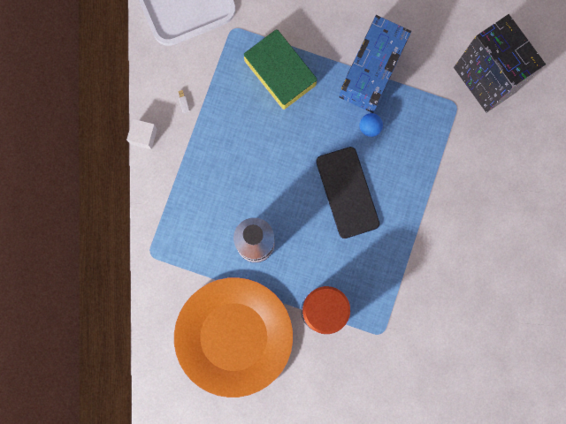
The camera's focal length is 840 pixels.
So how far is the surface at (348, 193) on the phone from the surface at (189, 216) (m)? 0.27
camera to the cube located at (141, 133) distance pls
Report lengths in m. 1.41
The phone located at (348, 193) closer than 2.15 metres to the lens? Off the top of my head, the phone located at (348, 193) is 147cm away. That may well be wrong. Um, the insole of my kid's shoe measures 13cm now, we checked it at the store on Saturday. yes
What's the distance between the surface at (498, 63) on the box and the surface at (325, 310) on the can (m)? 0.46
